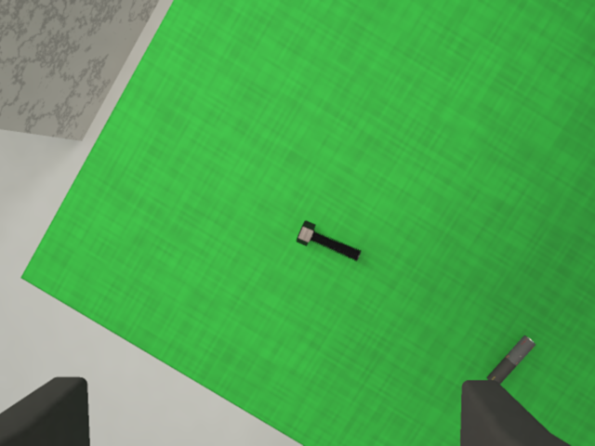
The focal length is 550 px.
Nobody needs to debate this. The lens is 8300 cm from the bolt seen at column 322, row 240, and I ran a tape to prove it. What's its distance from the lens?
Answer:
Roughly 41 cm. The 8300 cm figure must have the wrong number or unit.
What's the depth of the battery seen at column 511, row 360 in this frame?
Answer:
41 cm.
